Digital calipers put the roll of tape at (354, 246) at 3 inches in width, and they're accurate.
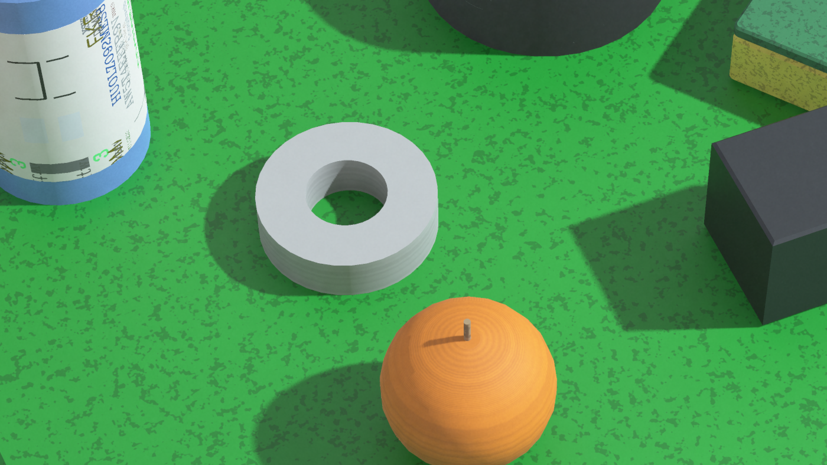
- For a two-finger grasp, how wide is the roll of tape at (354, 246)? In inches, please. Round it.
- 3 inches.
